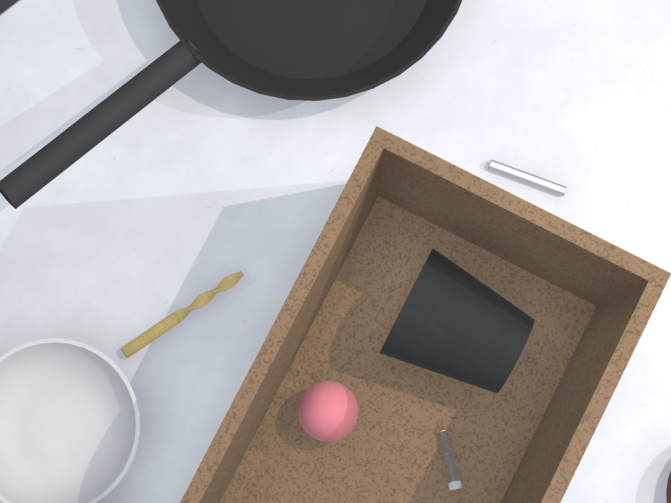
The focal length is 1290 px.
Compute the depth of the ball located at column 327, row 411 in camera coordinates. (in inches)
35.1 inches
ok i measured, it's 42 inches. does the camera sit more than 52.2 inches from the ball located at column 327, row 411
nope
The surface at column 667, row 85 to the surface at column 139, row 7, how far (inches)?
19 inches
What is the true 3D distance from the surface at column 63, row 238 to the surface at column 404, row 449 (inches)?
13.9 inches
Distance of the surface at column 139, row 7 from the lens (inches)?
46.1 inches
